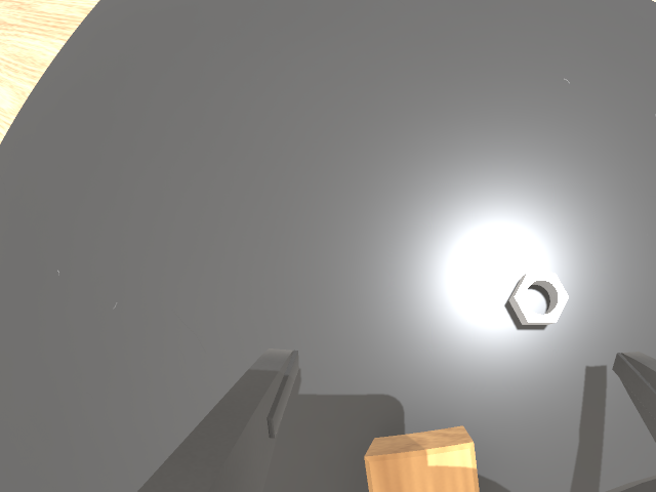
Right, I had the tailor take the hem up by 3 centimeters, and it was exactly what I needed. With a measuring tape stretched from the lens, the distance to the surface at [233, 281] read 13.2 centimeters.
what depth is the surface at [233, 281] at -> 13.2 centimeters.
